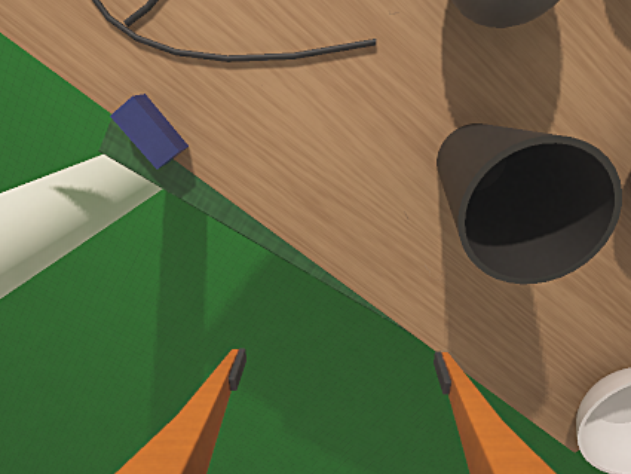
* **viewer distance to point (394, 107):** 256 mm
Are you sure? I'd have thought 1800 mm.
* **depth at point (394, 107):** 256 mm
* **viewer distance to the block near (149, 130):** 260 mm
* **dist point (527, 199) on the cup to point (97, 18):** 279 mm
